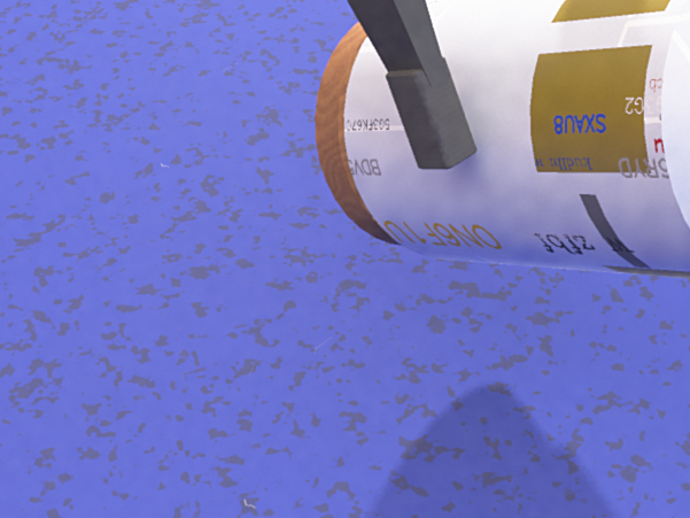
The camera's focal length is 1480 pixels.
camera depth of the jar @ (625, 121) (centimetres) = 33
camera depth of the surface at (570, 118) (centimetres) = 34
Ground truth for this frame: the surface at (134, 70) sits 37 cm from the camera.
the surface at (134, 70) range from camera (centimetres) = 37
